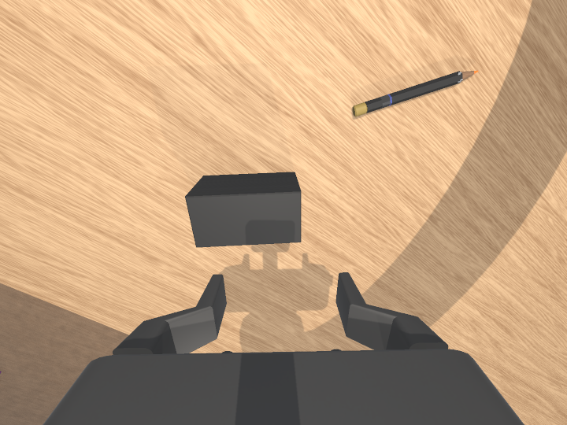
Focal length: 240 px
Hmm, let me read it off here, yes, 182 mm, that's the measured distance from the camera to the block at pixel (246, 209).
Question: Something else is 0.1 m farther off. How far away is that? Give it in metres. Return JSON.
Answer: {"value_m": 0.282}

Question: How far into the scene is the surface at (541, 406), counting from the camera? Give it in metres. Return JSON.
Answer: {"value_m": 0.435}

